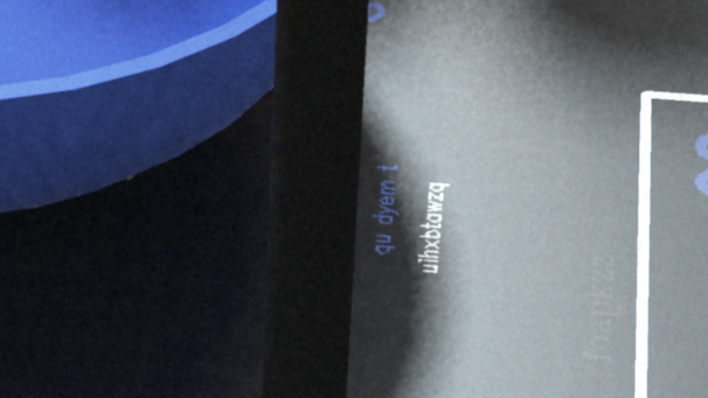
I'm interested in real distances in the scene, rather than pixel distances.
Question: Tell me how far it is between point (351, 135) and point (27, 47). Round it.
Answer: 8 inches

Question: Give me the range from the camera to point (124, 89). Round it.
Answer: 23 inches

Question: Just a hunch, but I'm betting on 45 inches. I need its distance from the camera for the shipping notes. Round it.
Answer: 23 inches

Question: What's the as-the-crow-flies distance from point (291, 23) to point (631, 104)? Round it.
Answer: 8 inches

